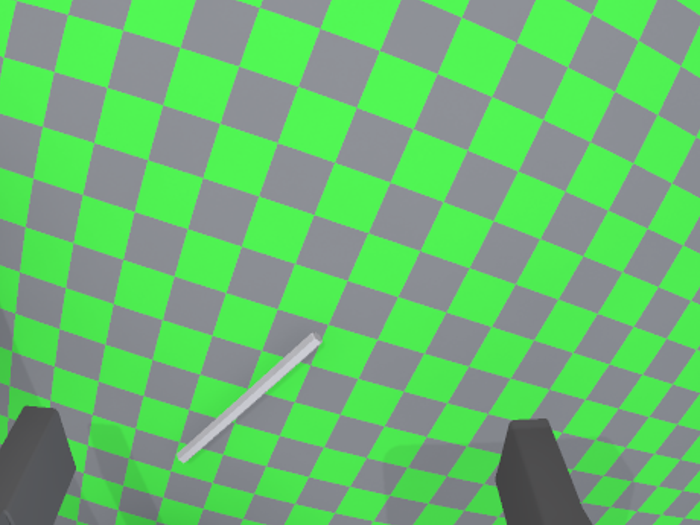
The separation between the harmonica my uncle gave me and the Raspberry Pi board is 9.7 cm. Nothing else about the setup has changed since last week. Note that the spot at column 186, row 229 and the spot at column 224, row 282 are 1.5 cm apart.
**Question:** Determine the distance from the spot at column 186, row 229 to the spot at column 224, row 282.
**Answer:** 1.5 cm

